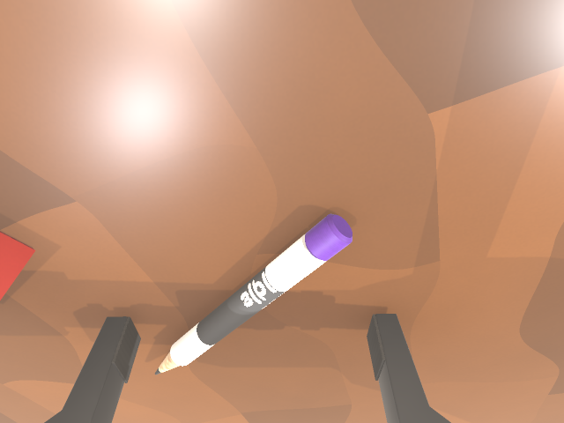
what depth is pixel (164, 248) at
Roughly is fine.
10 cm
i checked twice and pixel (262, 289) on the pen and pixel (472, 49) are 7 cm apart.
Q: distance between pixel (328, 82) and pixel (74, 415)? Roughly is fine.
10 cm
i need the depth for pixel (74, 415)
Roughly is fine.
9 cm
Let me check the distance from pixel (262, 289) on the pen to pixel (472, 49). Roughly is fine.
7 cm
